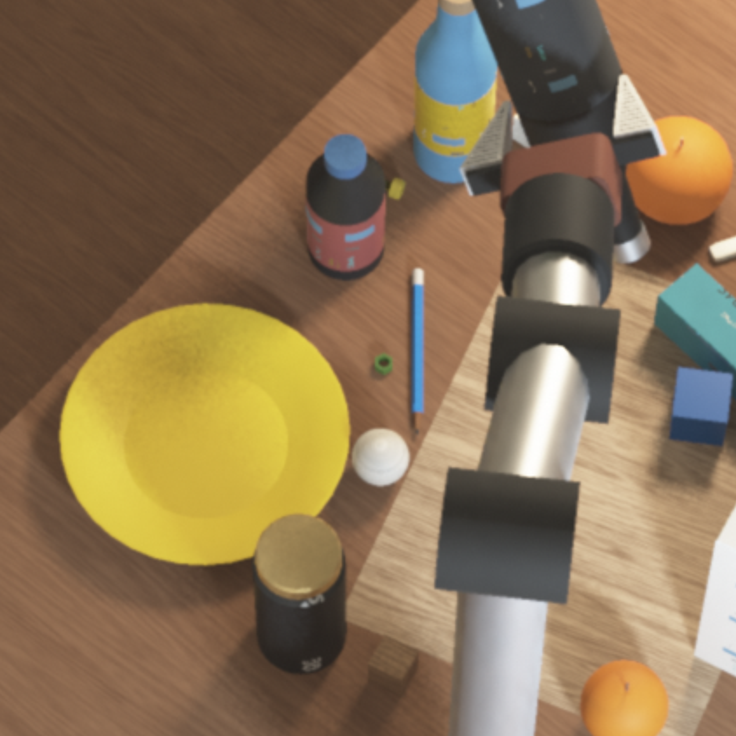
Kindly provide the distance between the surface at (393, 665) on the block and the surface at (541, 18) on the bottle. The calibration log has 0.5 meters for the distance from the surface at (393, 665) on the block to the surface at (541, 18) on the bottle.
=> In the real scene, the surface at (393, 665) on the block and the surface at (541, 18) on the bottle are separated by 0.5 meters, point to point.
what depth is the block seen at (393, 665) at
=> The depth of the block seen at (393, 665) is 2.8 meters.
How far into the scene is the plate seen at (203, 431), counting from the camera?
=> Along the camera's viewing axis, the plate seen at (203, 431) is 2.9 meters out.
